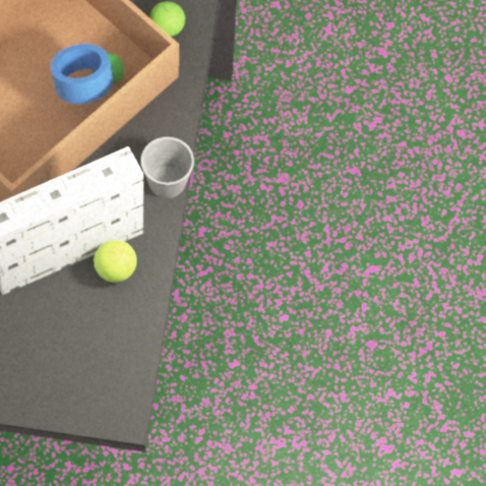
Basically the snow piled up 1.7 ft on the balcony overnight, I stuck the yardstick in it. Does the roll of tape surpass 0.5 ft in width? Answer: No
